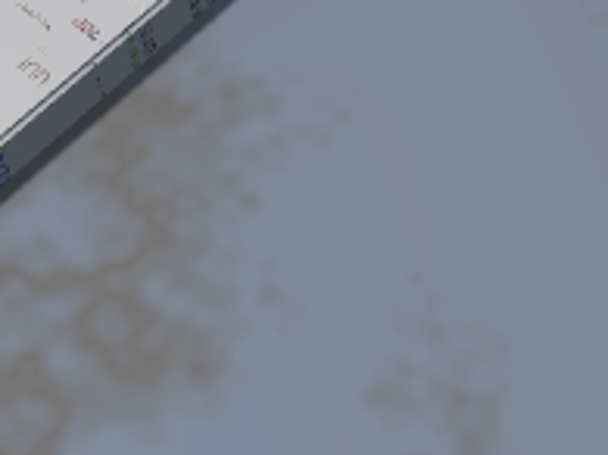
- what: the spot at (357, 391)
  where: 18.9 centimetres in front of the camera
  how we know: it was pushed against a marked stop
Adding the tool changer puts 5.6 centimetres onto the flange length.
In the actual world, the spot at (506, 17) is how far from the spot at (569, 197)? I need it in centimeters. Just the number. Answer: 2.8
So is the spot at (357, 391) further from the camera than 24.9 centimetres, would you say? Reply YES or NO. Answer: NO
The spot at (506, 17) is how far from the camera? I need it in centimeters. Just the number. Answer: 21.3
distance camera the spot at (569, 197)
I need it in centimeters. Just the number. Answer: 20
